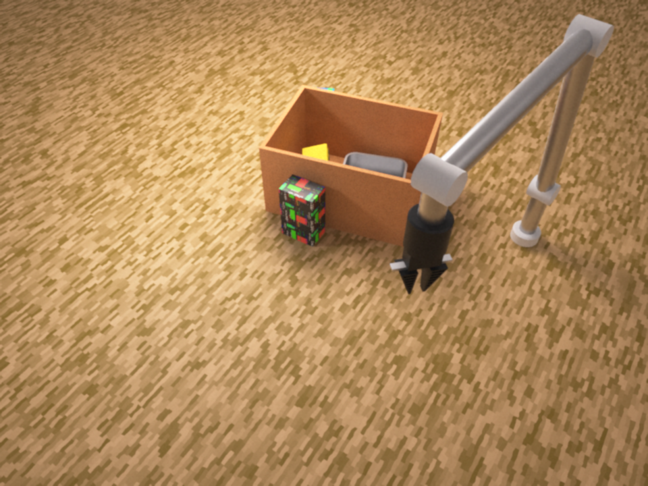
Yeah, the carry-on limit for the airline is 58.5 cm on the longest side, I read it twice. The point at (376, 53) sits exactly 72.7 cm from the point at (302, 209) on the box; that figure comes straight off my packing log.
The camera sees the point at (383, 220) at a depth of 98.6 cm.
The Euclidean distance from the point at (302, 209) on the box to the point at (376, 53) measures 72.7 cm.
